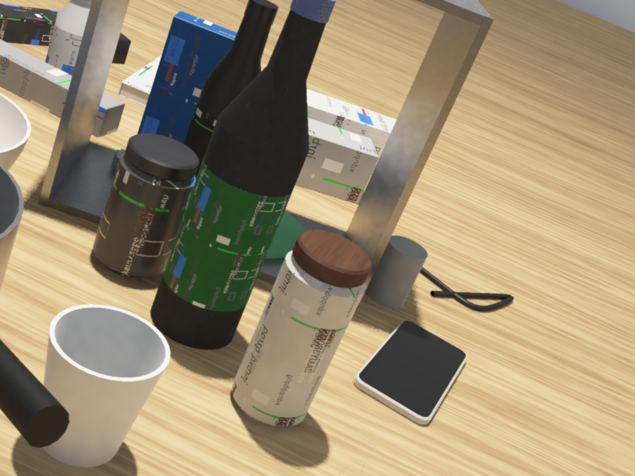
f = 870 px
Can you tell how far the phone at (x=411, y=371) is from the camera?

Estimated at 81.1 cm.

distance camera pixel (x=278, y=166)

Roughly 66 cm from the viewpoint.

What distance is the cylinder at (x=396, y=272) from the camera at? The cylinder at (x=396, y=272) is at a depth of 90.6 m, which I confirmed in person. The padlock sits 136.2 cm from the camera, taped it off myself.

Roughly 90.6 cm. The 90.6 m figure must have the wrong number or unit.

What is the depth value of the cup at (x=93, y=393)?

52.5 cm or so.

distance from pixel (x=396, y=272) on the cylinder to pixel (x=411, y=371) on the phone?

They're about 12.9 cm apart.

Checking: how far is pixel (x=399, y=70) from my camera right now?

Roughly 193.8 cm.

